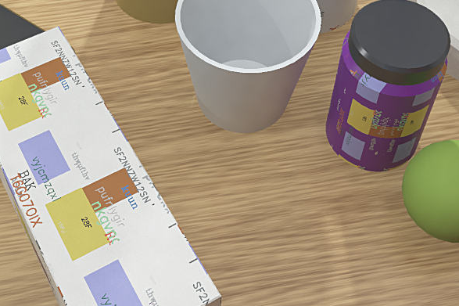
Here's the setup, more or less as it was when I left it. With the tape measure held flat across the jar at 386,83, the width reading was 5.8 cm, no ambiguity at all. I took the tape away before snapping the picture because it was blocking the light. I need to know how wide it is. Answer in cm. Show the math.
Actual size ≈ 5.8 cm (as stated)
Answer: 5.8 cm
